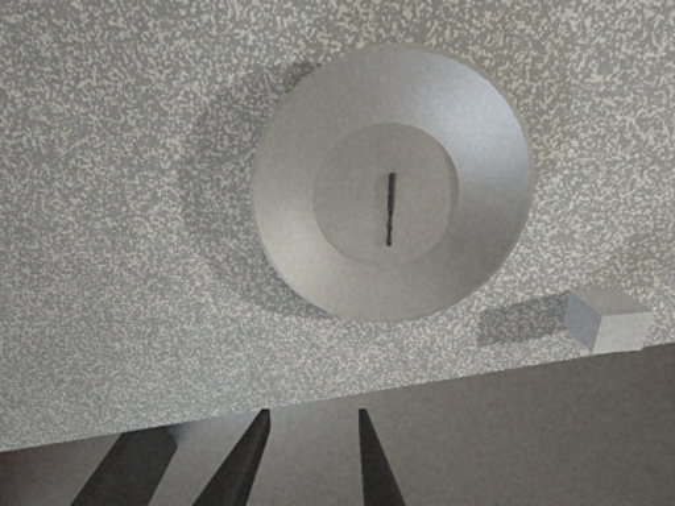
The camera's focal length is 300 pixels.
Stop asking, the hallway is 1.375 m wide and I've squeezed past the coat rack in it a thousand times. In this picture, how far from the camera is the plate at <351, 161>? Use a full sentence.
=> The camera is separated from the plate at <351, 161> by 0.217 m.
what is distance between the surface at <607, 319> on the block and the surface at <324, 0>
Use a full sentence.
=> The vector from the surface at <607, 319> on the block to the surface at <324, 0> has a length of 0.294 m.
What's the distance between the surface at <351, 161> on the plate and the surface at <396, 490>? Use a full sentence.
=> As the crow flies, the surface at <351, 161> on the plate to the surface at <396, 490> is 0.192 m.
